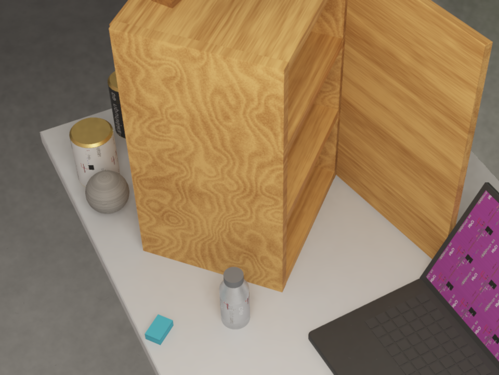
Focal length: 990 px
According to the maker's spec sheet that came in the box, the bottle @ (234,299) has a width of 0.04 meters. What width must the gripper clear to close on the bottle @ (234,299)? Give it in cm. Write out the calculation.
True span ≈ 4.0 cm (given)
There's nothing to calculate: the width is 4.0 cm.
